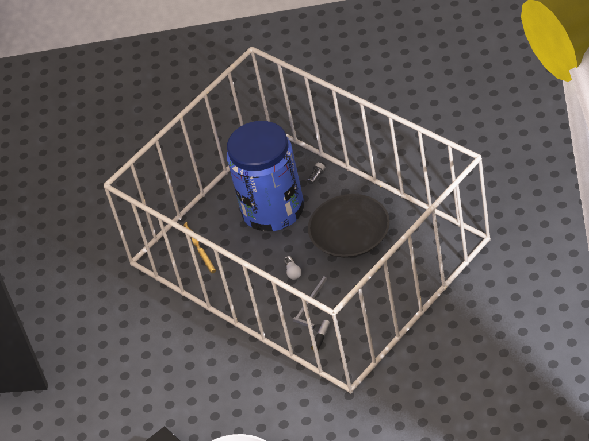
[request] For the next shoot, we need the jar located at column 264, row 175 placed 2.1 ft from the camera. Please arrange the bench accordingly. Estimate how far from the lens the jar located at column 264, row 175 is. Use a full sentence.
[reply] Seen from the camera, the jar located at column 264, row 175 lies at a depth of 7.7 ft.
